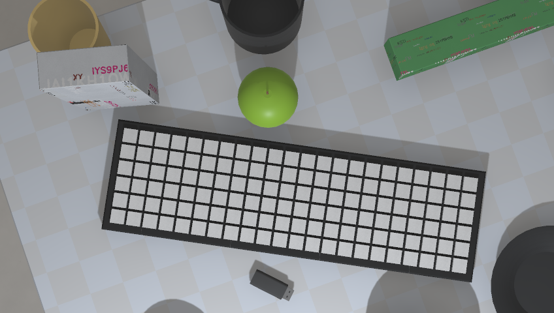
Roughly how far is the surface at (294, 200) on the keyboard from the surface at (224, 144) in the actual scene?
Around 0.104 m.
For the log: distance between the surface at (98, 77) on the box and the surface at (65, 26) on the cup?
0.176 m or so.
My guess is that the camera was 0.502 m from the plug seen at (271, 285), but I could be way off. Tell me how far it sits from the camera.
Approximately 0.834 m.
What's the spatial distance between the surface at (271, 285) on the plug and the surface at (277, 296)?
That's roughly 0.014 m.
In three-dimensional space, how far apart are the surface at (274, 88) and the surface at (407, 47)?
It comes to 0.161 m.
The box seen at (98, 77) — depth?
Roughly 0.682 m from the viewpoint.
